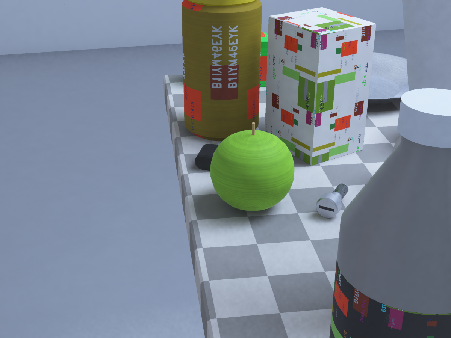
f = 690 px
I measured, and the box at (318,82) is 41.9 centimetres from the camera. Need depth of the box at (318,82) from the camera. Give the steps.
Depth = 41.9 cm, as given
Answer: 41.9 cm
